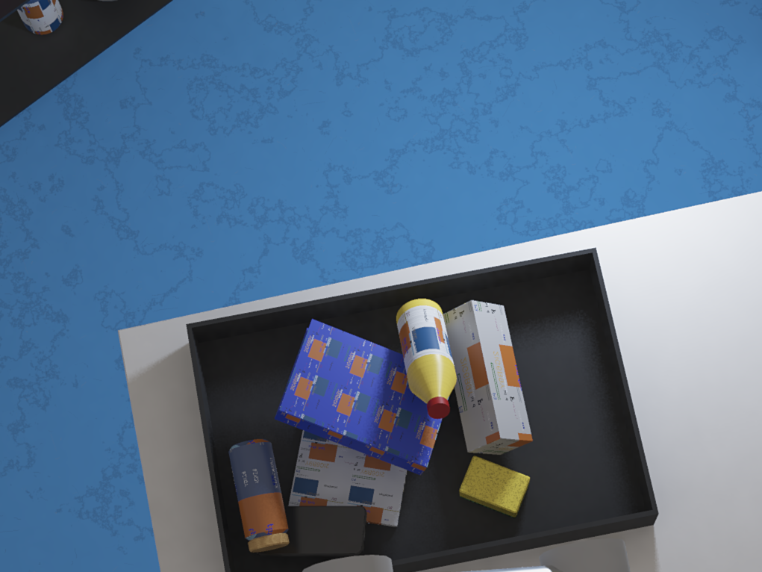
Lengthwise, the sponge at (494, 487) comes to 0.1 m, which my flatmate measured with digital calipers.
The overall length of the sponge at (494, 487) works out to 0.1 m.
